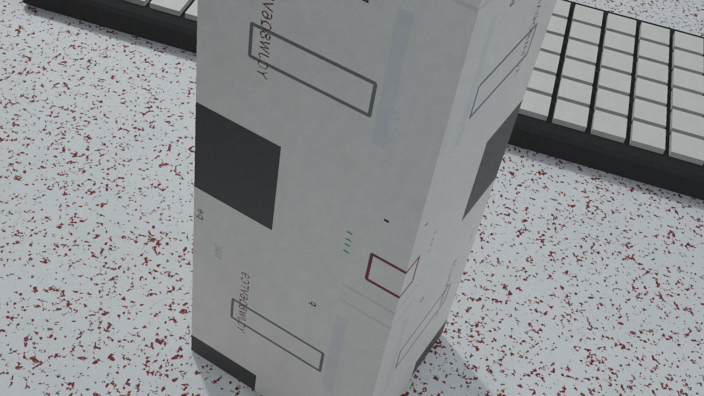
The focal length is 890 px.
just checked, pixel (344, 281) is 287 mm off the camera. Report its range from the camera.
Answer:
287 mm
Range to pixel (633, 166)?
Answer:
477 mm
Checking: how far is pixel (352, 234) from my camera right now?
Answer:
272 mm
